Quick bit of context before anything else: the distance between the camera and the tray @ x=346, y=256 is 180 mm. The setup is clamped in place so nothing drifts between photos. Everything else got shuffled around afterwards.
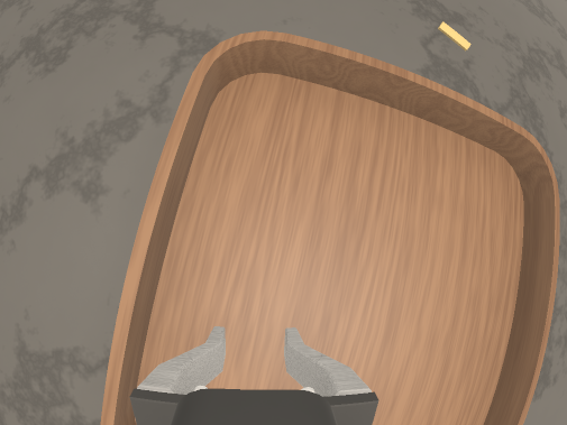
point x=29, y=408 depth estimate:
136 mm
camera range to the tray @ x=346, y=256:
180 mm
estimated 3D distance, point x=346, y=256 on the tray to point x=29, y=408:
245 mm
